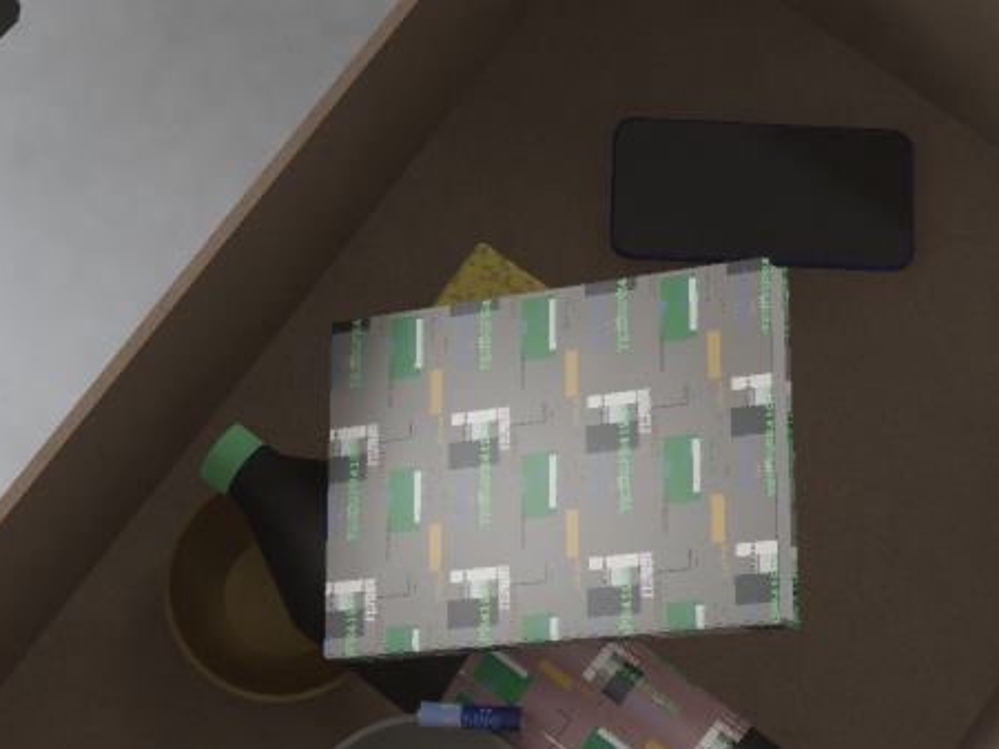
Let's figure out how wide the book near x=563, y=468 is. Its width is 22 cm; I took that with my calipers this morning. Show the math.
Real size = 22.0 cm (from the question)
Answer: 22.0 cm
